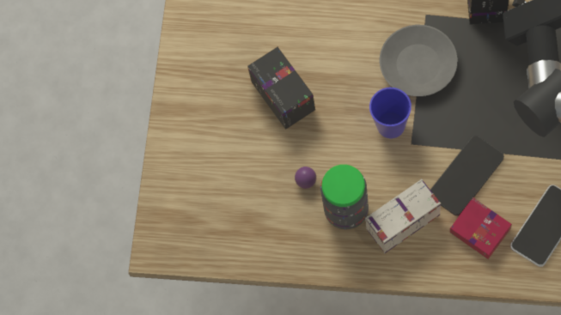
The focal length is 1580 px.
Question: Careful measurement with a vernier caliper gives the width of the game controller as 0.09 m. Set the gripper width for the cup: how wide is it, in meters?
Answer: Approximately 0.08 m

